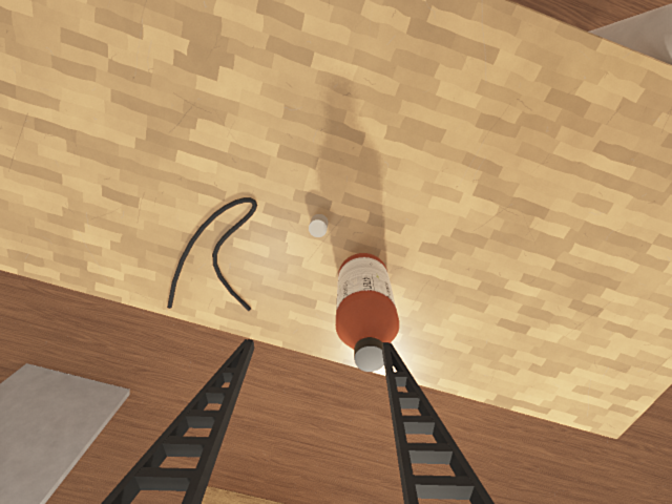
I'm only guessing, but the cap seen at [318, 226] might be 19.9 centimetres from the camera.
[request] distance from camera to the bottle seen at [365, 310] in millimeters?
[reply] approx. 324 millimetres
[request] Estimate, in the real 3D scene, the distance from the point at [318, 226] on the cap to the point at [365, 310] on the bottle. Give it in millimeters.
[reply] approx. 128 millimetres
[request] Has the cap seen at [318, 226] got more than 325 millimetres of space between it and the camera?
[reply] yep
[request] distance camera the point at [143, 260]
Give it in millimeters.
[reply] approx. 455 millimetres
